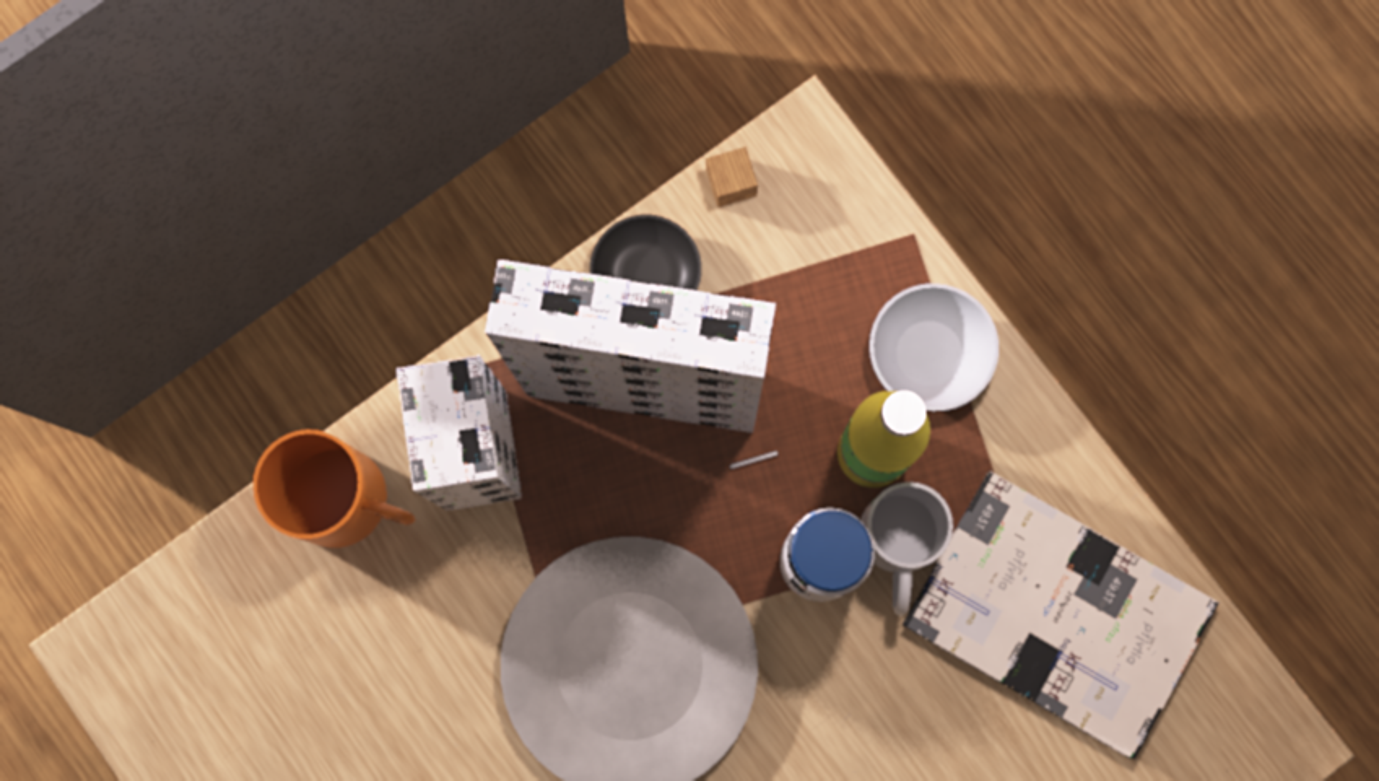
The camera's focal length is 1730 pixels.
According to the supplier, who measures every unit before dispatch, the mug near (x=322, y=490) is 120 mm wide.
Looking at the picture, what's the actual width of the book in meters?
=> About 0.18 metres
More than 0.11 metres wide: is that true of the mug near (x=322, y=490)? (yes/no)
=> Yes
